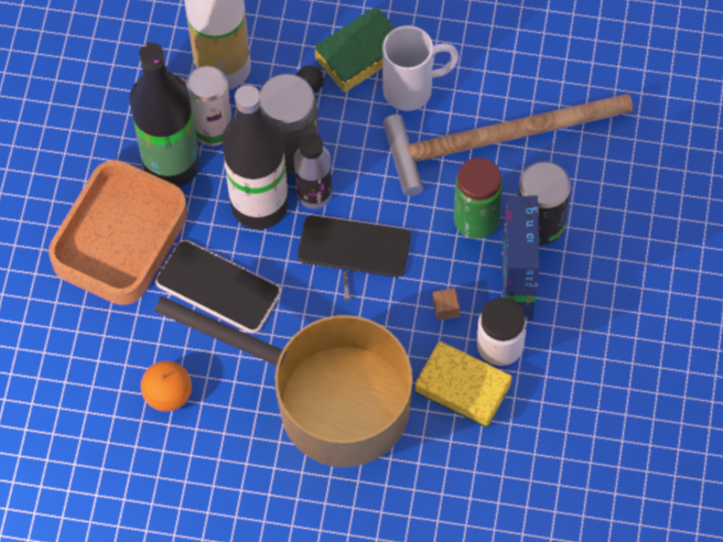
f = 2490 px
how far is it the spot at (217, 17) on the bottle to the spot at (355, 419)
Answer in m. roughly 0.54m
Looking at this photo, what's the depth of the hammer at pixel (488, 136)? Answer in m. roughly 3.3m
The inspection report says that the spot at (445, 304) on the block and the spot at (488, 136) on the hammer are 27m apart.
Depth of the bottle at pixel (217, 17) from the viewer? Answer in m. roughly 3.18m
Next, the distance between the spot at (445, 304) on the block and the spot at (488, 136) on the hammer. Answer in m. It looks closer to 0.25m, so I'd double-check that 27m.
